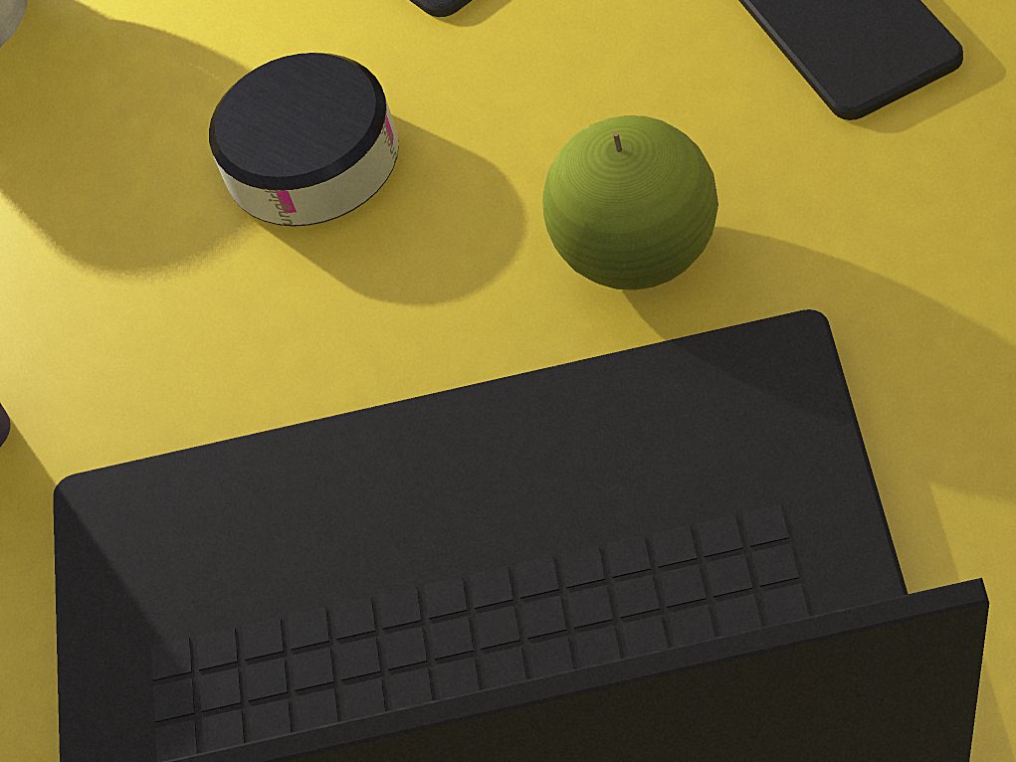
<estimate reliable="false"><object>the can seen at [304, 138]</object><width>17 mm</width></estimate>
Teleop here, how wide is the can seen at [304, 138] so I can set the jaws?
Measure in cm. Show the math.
Distance from the camera ≈ 103.5 cm
Endpoints: (218, 168), (389, 111)
Apparent span = √((389 − 218)² + (168 − 111)²) = 180 px
Focal length ≈ 2230 px
True span = distance from the camera × apparent span / focal length = 103.5 × 180 / 2230 = 8.4 cm
